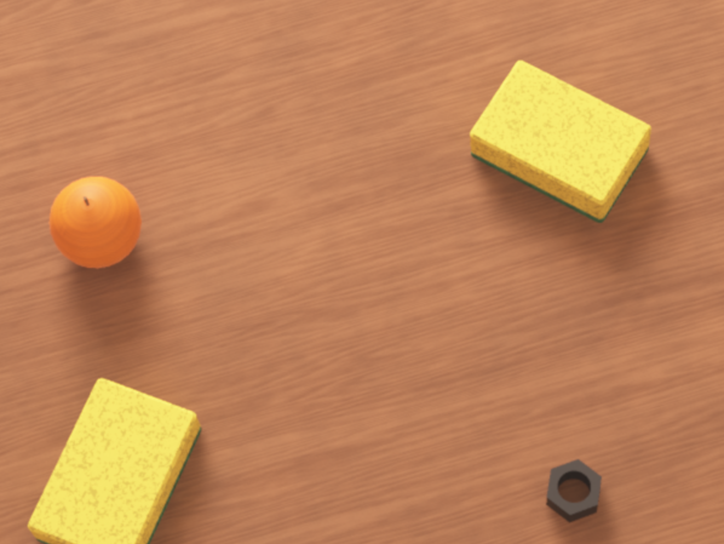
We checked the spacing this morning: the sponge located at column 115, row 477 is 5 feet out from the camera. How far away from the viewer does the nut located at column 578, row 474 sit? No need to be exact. 5 feet
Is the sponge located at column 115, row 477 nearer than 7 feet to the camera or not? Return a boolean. True
